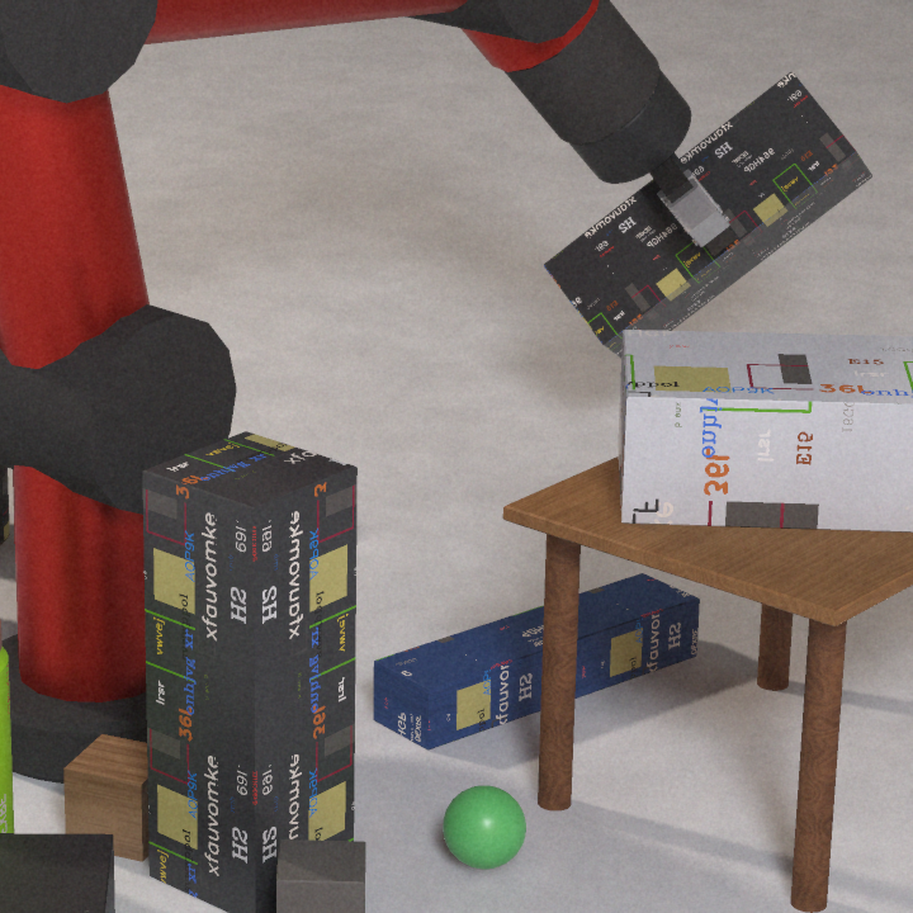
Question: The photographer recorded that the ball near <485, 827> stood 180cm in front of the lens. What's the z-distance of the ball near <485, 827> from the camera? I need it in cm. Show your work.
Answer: Depth = 180.0 cm, as given
There's nothing to calculate: the depth is 180.0 cm.
